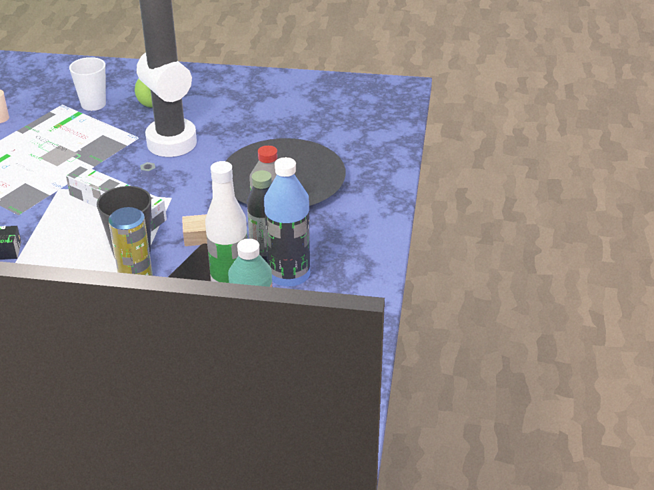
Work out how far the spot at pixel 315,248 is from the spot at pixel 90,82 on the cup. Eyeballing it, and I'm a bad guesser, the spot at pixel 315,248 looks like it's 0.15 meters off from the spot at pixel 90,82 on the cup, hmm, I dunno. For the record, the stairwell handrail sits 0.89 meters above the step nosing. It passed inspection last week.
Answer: about 0.61 meters
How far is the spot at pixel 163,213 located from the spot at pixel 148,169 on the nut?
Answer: about 0.14 meters
